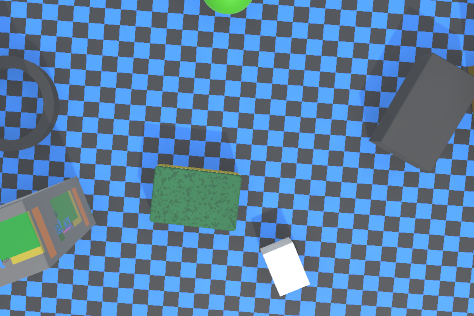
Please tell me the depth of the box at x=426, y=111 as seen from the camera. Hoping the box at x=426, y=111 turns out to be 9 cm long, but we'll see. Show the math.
Physical size: about 10.6 cm
Endpoints: (399, 157), (453, 64)
Apparent size = sqrt((453 - 399)^2 + (157 - 64)^2) = 108 px
Focal length: about 620 px
Distance from the camera = focal length * physical size / apparent size = 620 * 10.6 / 108 = 60.9 cm
